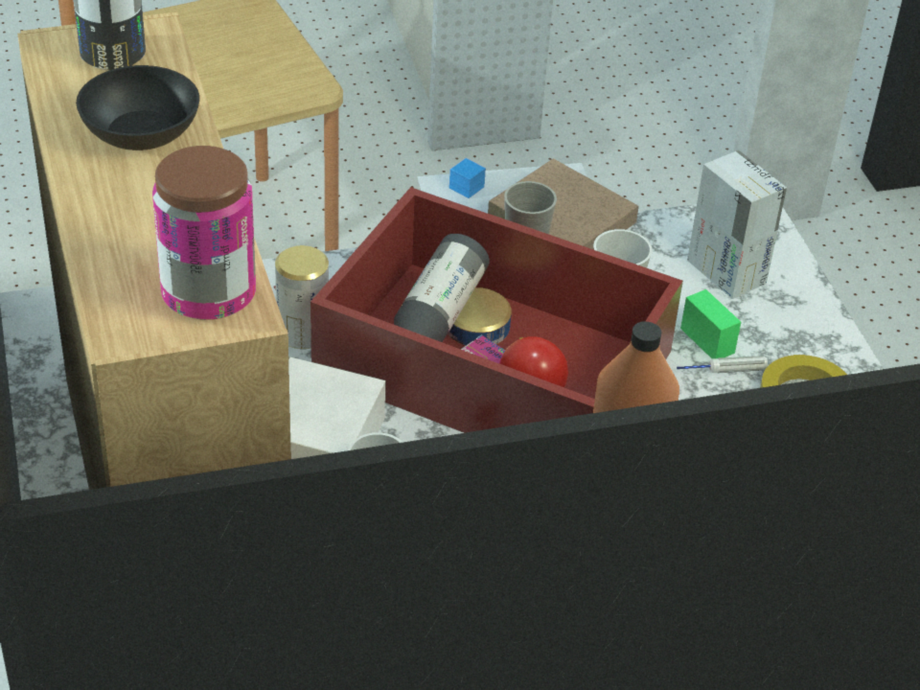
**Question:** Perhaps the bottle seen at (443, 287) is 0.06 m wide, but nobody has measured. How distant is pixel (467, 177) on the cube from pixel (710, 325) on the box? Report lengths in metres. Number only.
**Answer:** 0.43

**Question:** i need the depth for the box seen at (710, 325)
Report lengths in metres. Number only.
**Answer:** 2.26

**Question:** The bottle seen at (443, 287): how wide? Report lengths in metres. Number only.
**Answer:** 0.07

